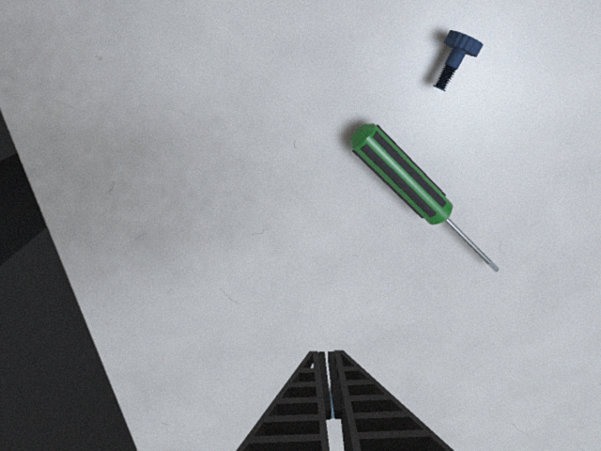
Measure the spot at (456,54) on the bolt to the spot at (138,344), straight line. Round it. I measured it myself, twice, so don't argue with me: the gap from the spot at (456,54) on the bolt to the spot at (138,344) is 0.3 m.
0.3 m
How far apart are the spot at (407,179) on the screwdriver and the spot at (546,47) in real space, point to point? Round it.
About 0.11 m
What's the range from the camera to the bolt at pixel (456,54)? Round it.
About 0.23 m
